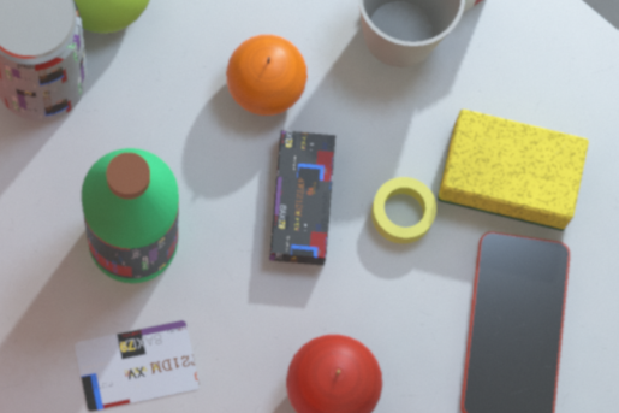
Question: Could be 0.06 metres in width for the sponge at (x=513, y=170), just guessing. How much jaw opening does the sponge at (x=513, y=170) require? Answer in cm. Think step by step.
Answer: Distance from the camera ≈ 158.2 cm
Endpoints: (503, 215), (525, 123)
Span in the image = sqrt((525 - 503)^2 + (215 - 123)^2) = 95 px
Focal length ≈ 2070 px
Real span = distance from the camera * span in the image / focal length = 158.2 * 95 / 2070 = 7.3 cm
